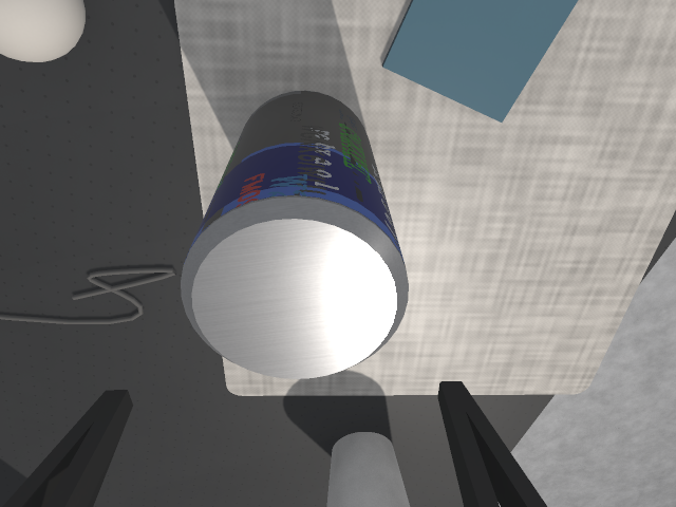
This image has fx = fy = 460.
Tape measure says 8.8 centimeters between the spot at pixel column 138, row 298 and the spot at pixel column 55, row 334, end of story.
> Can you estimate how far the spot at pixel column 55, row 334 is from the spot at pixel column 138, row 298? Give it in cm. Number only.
8.8
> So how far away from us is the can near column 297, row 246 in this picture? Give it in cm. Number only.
16.1
